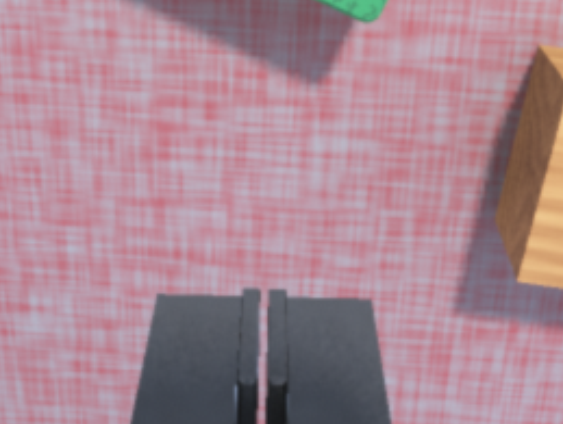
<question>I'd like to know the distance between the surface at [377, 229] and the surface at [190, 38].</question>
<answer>Straight line: 0.077m.</answer>
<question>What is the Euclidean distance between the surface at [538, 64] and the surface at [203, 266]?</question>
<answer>It's about 0.112m.</answer>
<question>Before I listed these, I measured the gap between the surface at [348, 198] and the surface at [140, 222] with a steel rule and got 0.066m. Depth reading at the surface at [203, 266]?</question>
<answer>0.326m.</answer>
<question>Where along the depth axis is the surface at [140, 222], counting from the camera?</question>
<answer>It's 0.321m away.</answer>
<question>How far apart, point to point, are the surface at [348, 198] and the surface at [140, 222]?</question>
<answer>It comes to 0.066m.</answer>
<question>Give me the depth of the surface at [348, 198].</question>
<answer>The depth is 0.315m.</answer>
